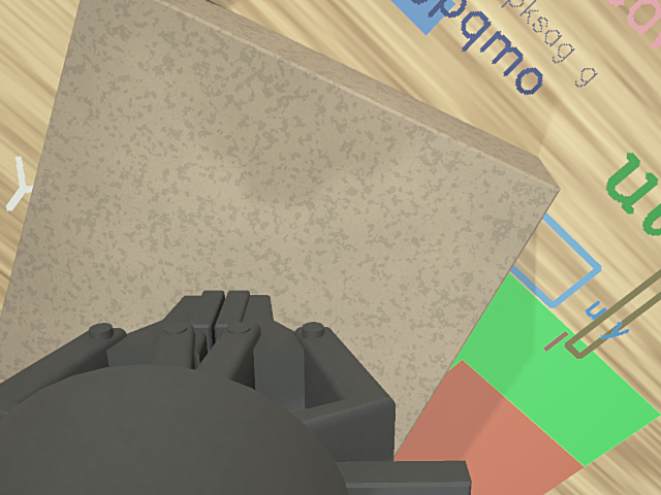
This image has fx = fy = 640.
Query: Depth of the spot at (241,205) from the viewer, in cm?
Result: Approximately 19.9 centimetres
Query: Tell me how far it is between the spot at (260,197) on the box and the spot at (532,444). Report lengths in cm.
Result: Approximately 16 centimetres
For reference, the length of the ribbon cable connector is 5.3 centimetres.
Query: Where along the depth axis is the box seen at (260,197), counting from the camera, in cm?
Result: Approximately 19.7 centimetres
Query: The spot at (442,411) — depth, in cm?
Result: Approximately 26.5 centimetres
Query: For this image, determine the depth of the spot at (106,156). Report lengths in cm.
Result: Approximately 19.8 centimetres
